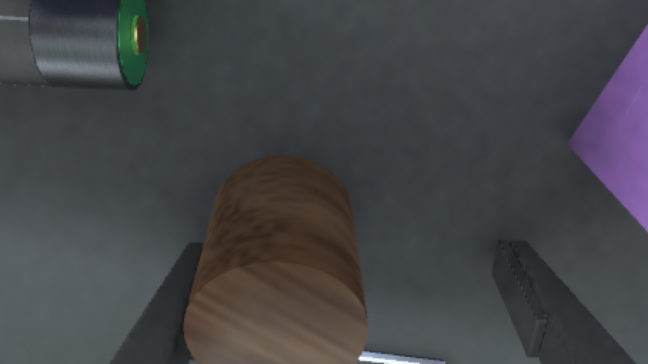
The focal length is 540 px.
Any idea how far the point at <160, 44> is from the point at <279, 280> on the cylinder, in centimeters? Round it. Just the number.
6
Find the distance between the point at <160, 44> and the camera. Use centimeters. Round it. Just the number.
11
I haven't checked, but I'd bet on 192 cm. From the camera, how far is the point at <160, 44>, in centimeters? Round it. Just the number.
11
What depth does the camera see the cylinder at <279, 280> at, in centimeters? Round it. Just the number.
10
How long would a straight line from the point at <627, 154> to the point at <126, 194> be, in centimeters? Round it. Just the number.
11
